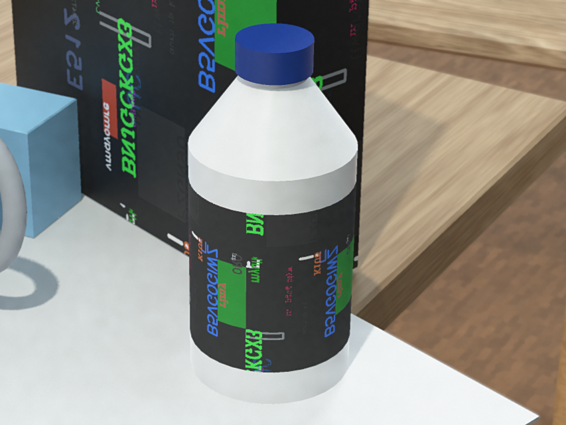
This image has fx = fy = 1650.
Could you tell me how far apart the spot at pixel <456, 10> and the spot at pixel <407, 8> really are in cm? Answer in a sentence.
Going straight from the spot at pixel <456, 10> to the spot at pixel <407, 8> covers 5 cm.
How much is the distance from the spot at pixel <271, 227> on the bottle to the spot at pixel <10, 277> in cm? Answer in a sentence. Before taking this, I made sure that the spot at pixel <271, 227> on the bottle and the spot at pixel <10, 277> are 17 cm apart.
In the real scene, the spot at pixel <271, 227> on the bottle and the spot at pixel <10, 277> are separated by 17 cm, point to point.
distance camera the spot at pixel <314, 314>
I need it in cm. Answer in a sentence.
Measured from the camera, the spot at pixel <314, 314> is 63.7 cm away.
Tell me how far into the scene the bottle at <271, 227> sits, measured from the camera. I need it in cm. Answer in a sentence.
The bottle at <271, 227> is at a depth of 61.3 cm.
